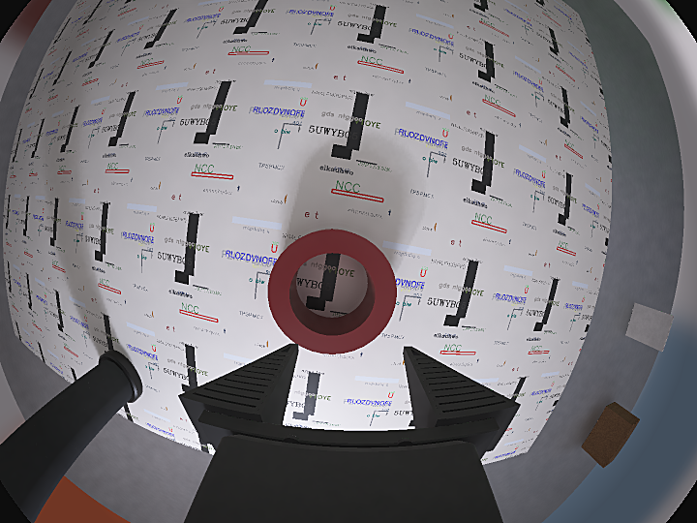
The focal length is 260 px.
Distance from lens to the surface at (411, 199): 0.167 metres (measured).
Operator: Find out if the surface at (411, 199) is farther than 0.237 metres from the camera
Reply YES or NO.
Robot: NO.
